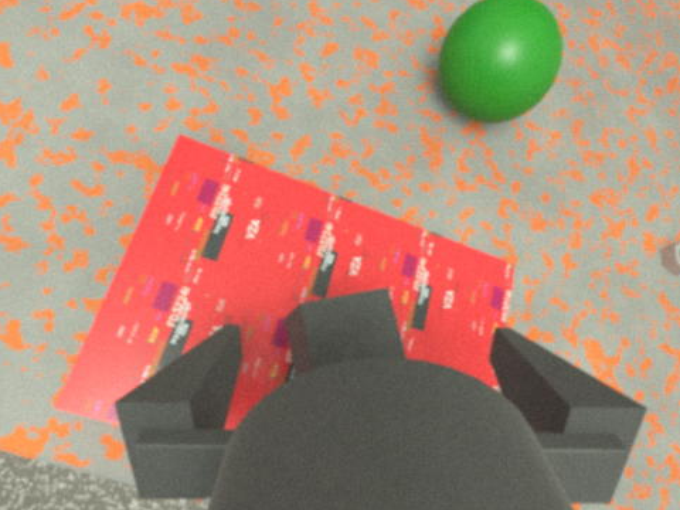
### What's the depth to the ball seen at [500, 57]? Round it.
about 9 inches

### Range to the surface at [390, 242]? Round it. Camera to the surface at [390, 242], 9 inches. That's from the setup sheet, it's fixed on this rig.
9 inches

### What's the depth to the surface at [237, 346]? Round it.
about 6 inches

